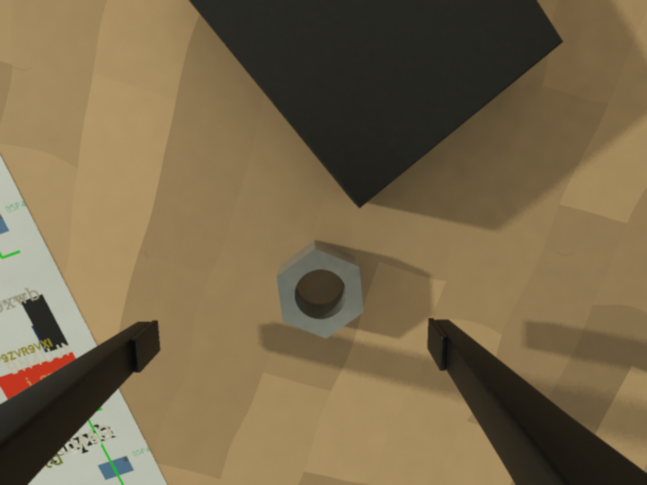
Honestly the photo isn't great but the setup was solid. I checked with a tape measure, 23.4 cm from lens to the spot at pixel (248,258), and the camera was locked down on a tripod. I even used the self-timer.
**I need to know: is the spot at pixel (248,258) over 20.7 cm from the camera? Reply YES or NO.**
YES

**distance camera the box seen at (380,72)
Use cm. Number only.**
17.5

